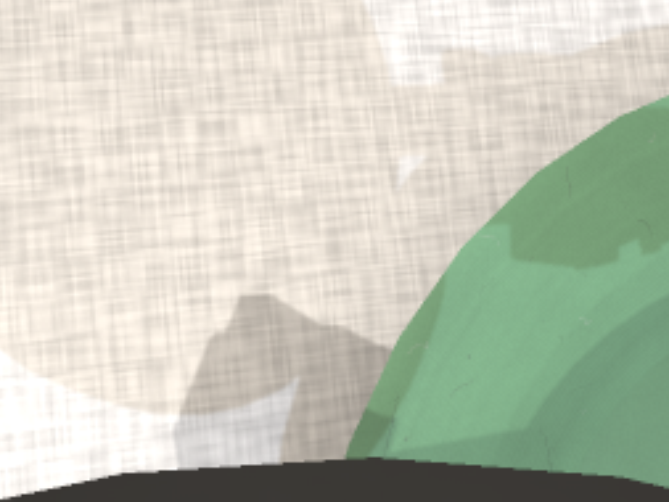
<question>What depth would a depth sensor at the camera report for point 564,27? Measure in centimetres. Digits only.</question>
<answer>15.8</answer>
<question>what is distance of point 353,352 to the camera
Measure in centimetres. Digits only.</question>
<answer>14.8</answer>
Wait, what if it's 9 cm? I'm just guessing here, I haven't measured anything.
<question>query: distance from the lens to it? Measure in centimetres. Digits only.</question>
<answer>14.8</answer>
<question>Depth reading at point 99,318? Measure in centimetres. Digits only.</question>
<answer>14.6</answer>
